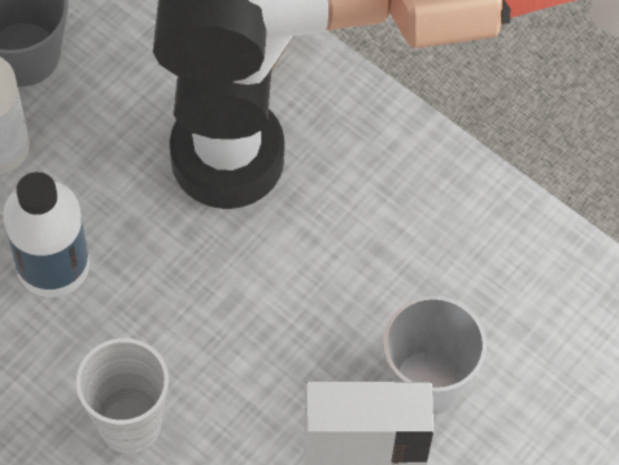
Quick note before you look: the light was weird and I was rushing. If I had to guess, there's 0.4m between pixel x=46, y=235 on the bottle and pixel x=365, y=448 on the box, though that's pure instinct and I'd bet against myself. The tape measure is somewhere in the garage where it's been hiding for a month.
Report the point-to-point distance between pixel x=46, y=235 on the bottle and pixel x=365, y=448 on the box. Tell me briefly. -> 0.31m or so.
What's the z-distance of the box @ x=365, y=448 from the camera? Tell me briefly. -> It's roughly 1.4m from the lens.
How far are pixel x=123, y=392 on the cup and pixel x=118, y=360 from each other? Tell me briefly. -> They're about 0.05m apart.
